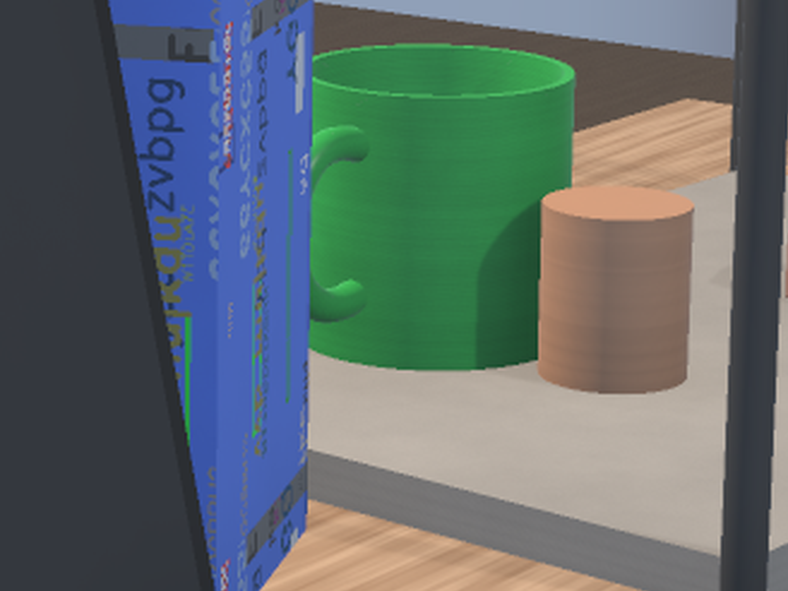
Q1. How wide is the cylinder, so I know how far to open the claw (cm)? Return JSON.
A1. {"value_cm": 4.1}

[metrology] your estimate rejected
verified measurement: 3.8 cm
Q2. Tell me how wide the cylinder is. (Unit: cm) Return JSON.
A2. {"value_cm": 3.8}

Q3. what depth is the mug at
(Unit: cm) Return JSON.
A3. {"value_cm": 89.4}

